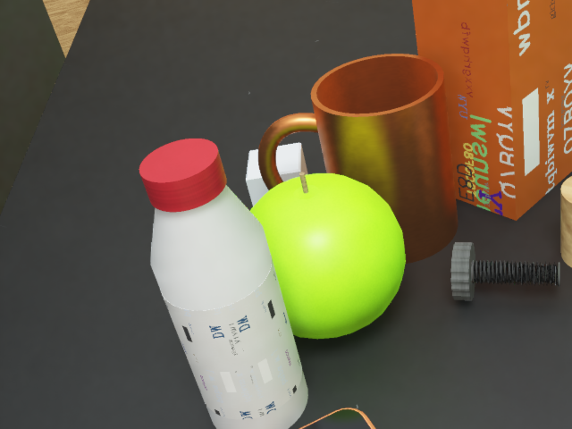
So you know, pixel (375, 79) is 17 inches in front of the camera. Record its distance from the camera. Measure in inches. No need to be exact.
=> I'll go with the given 17 inches.
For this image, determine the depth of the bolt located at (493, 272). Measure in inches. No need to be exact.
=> Depth: 15 inches.
